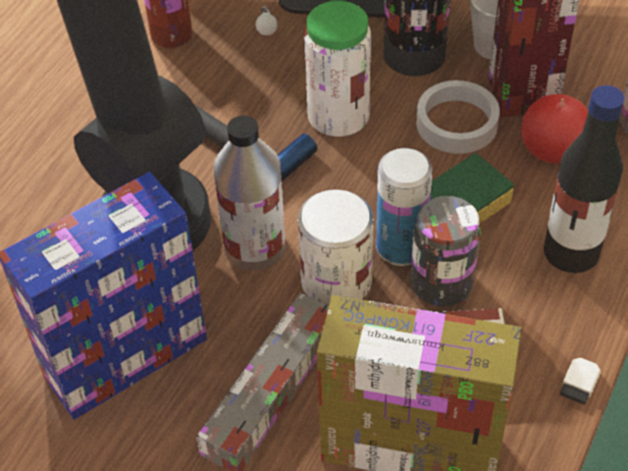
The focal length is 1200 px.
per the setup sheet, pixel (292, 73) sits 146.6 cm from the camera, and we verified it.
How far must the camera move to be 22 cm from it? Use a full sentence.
It works out to 124.6 cm.

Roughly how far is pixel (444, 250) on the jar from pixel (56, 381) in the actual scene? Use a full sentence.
Taking depth into account, pixel (444, 250) on the jar and pixel (56, 381) are 39.2 cm apart.

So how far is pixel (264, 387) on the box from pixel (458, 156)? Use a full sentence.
Going straight from pixel (264, 387) on the box to pixel (458, 156) covers 39.1 cm.

